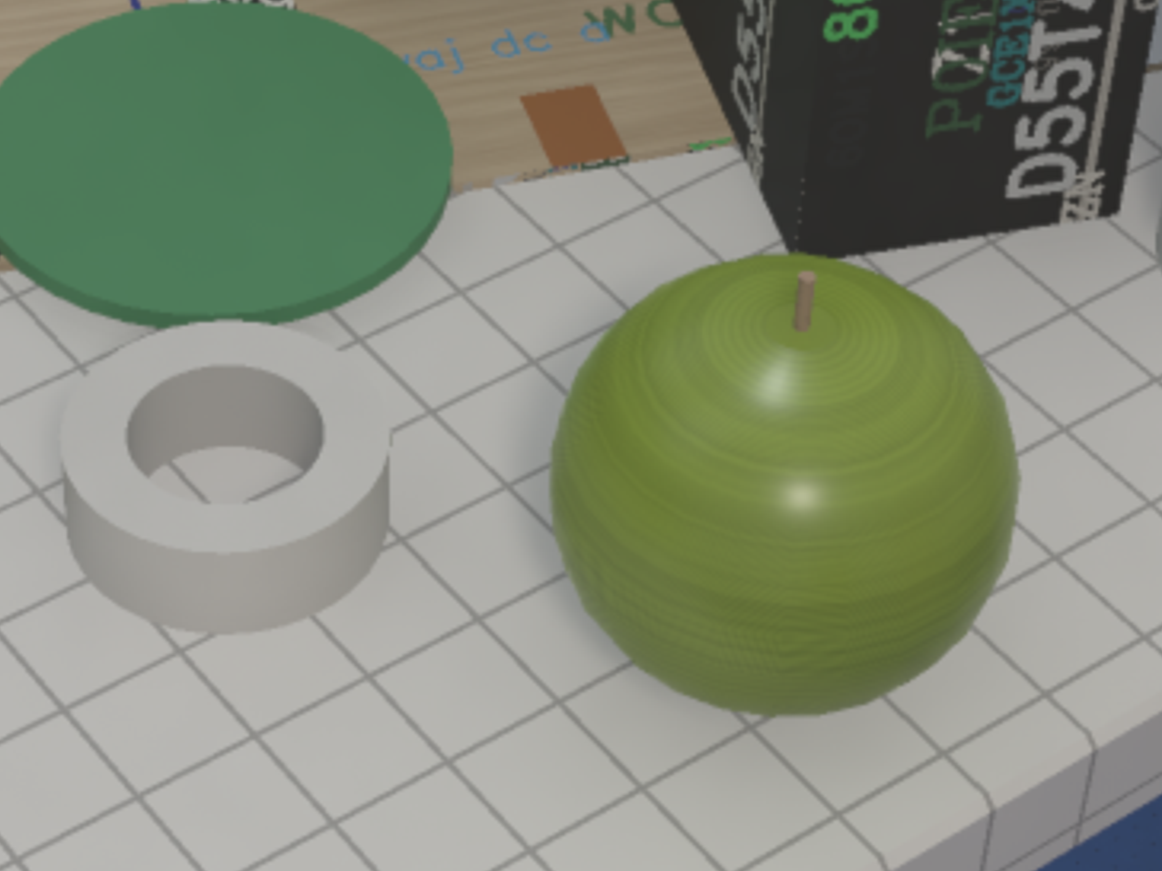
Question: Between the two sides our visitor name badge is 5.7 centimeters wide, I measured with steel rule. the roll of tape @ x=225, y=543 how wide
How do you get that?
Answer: Distance ≈ 61.1 cm
Edges: (65, 478), (387, 478)
Size in pixels = 387 - 65 = 322 px
Focal length ≈ 3820 px
True size = distance · size in pixels / focal length = 61.1 · 322 / 3820 = 5.2 cm
